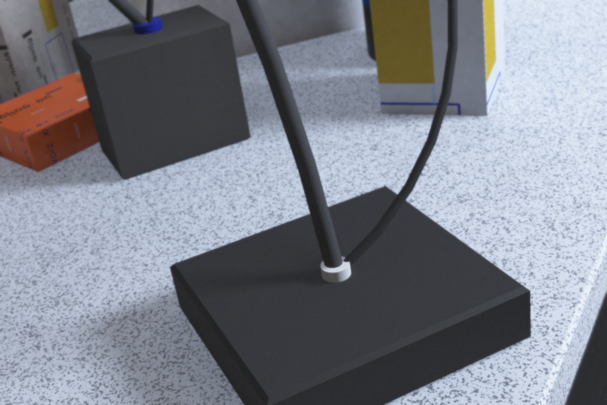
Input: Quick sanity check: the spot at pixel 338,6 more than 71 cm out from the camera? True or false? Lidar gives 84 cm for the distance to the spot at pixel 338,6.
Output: True
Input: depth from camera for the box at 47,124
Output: The depth is 66 cm.
